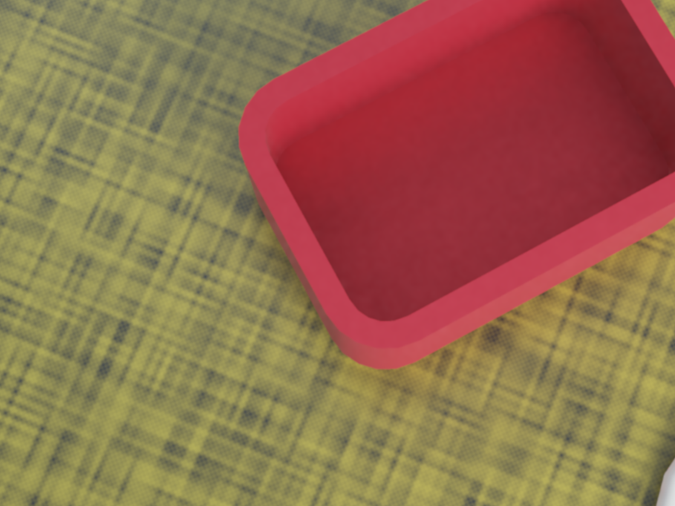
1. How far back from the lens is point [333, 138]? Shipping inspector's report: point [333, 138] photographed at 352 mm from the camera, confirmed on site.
352 mm.
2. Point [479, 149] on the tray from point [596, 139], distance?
About 29 mm.
